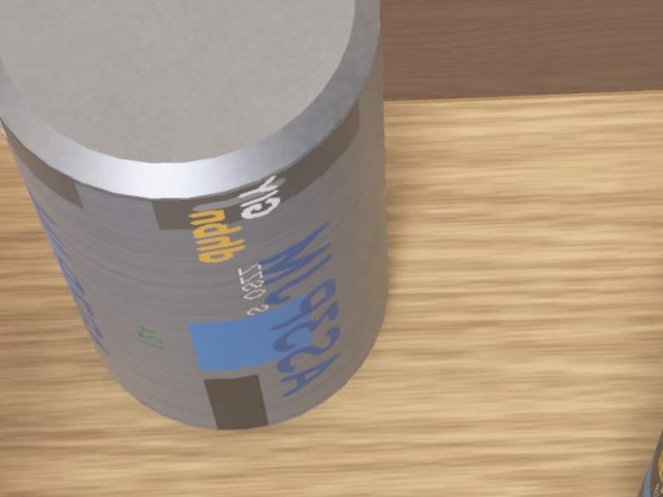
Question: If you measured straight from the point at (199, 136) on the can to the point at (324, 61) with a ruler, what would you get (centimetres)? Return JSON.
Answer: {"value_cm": 2.3}

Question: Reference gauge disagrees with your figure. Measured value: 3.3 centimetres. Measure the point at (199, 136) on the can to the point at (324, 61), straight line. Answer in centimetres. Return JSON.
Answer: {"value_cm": 3.3}

